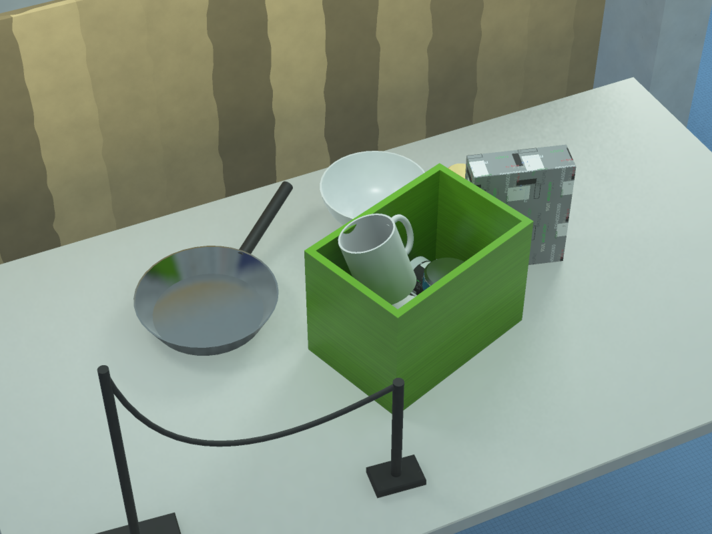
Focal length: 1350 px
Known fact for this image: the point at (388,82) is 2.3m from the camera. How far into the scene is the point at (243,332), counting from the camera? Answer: In camera coordinates, the point at (243,332) has a depth of 1.9m.
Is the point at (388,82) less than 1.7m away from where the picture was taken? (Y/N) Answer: N
